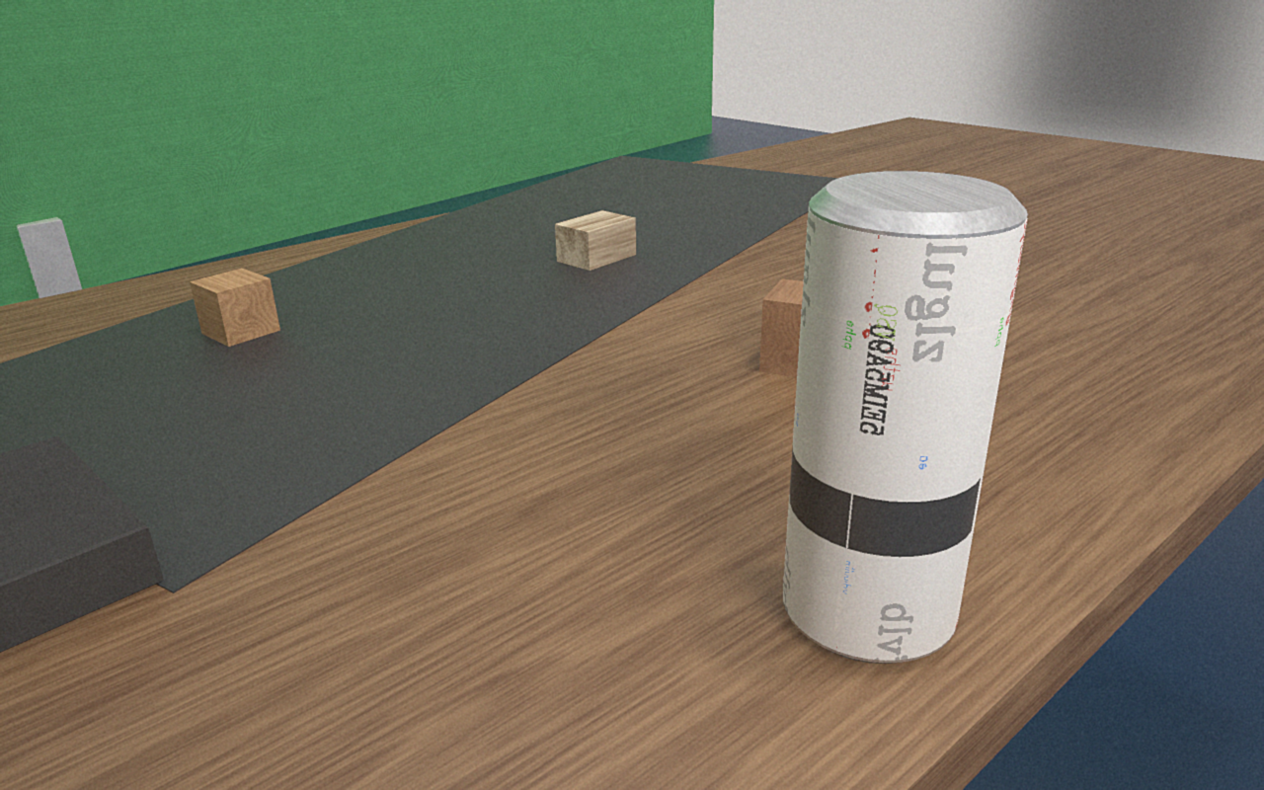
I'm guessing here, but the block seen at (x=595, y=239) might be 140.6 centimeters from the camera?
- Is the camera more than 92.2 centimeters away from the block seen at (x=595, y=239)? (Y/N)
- N
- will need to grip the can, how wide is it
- 5.1 centimeters
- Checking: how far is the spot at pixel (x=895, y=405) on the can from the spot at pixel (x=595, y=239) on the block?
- 39.9 centimeters
